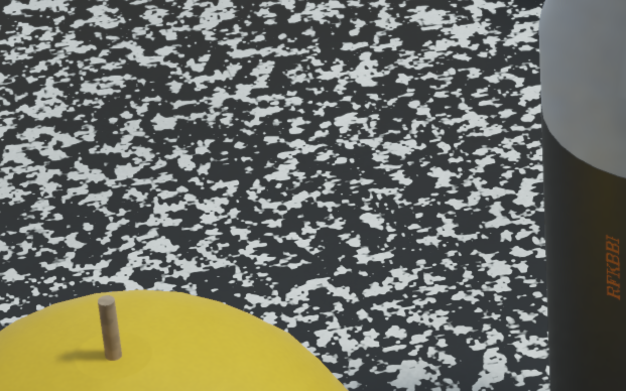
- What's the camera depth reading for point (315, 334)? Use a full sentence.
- Along the camera's viewing axis, point (315, 334) is 0.58 m out.
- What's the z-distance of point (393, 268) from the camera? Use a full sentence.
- Along the camera's viewing axis, point (393, 268) is 0.595 m out.
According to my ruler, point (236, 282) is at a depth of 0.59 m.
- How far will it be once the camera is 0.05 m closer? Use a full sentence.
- That would be 0.54 m.
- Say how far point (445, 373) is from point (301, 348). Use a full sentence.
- The vector from point (445, 373) to point (301, 348) has a length of 0.094 m.
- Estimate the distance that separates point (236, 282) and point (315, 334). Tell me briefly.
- Straight-line distance, point (236, 282) to point (315, 334): 0.023 m.
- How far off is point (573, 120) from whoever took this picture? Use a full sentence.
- Seen from the camera, point (573, 120) lies at a depth of 0.462 m.
